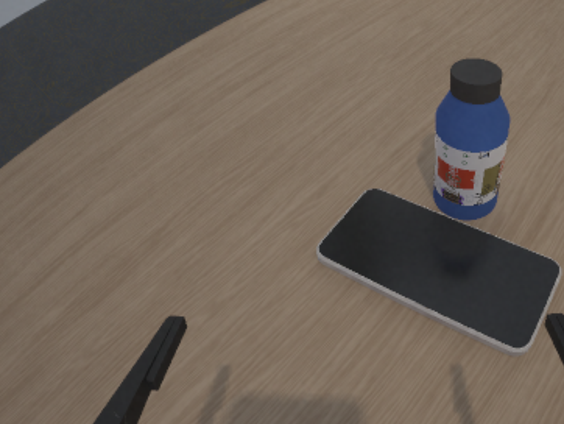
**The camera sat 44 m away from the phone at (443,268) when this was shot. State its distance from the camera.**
That 44 m doesn't fit this picture. I'd estimate 0.26 m.

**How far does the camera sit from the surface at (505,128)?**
0.238 m

